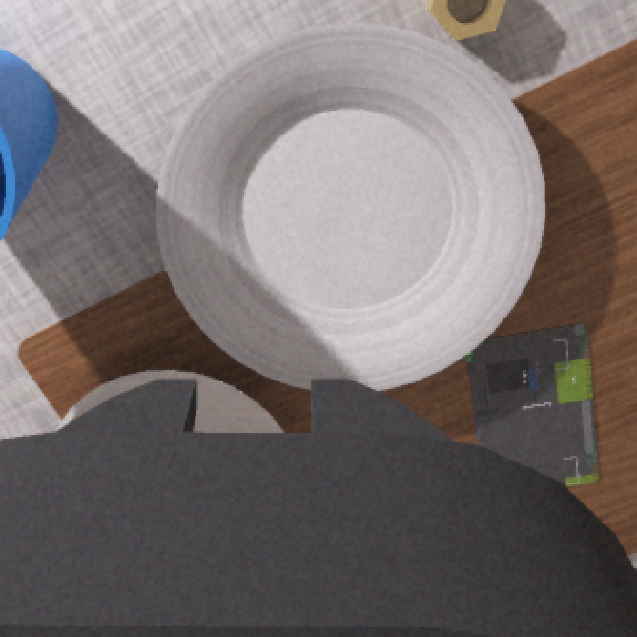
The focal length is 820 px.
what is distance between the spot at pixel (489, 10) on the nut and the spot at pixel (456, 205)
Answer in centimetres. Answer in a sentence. Measured in 3D, the distance from the spot at pixel (489, 10) on the nut to the spot at pixel (456, 205) is 7.7 cm.
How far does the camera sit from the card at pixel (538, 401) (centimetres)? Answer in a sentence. The camera sees the card at pixel (538, 401) at a depth of 38.4 cm.
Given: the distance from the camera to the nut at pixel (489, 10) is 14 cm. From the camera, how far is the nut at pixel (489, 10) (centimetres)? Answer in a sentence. Along the camera's viewing axis, the nut at pixel (489, 10) is 14 cm out.
